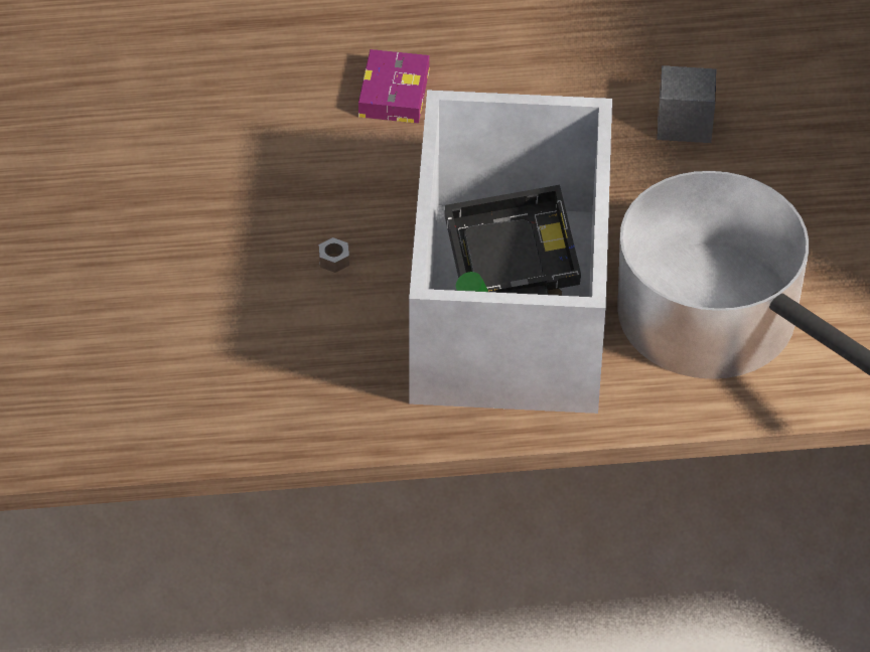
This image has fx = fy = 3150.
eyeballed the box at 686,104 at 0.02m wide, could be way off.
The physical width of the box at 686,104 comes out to 0.06m.
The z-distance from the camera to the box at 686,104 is 3.55m.
